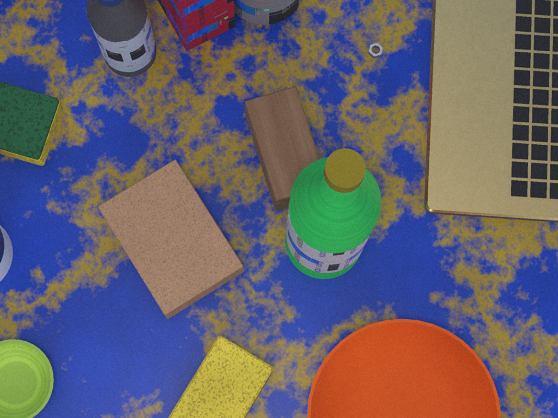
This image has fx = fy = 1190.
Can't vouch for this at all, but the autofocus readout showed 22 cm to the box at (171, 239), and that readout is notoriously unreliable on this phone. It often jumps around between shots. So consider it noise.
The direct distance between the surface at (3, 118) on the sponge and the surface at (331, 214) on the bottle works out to 38.8 cm.
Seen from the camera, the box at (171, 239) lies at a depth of 113.5 cm.
